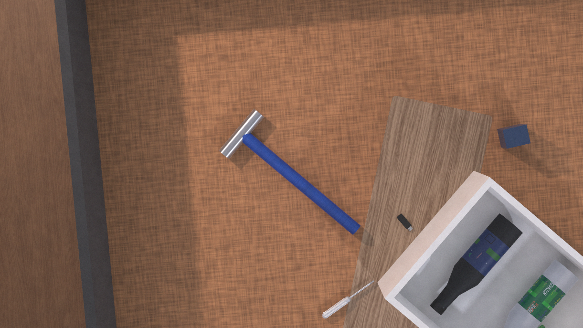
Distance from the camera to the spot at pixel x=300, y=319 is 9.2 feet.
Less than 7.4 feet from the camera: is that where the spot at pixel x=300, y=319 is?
Nope
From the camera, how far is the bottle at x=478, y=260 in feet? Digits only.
8.9
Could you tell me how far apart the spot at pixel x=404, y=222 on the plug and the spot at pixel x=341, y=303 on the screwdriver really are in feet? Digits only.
0.9
